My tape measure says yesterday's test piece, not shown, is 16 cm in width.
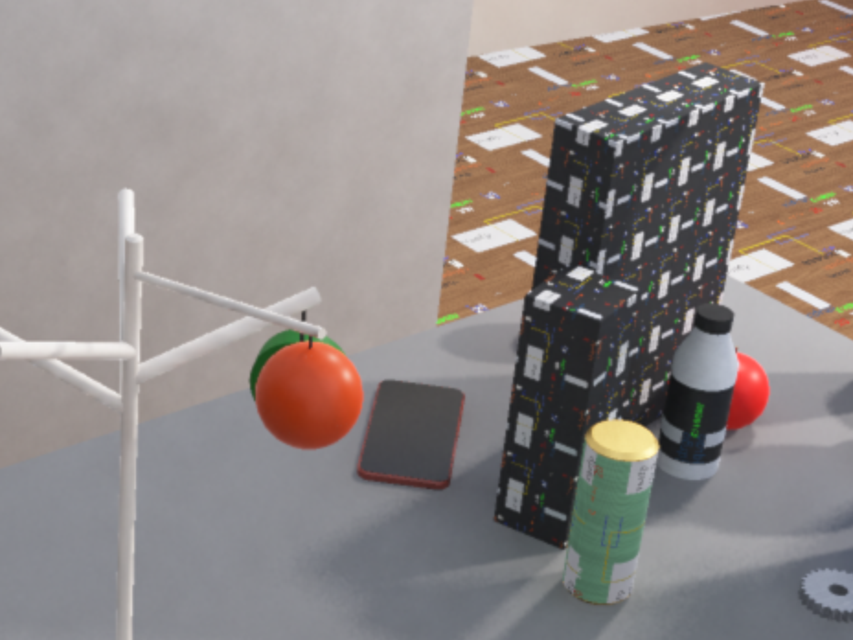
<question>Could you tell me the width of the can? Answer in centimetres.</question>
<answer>5.2 cm.</answer>
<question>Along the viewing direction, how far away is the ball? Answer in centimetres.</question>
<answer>102.9 cm.</answer>
